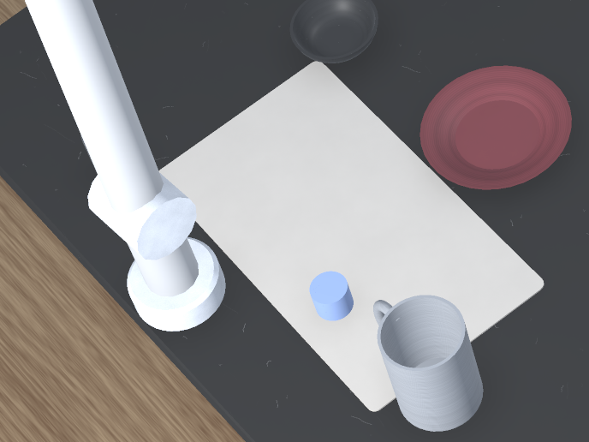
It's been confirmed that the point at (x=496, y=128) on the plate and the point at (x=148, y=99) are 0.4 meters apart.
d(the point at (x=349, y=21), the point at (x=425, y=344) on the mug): 0.5 meters
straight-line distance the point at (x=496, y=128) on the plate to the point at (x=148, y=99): 0.4 meters
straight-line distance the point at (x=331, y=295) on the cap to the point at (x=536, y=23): 0.4 meters
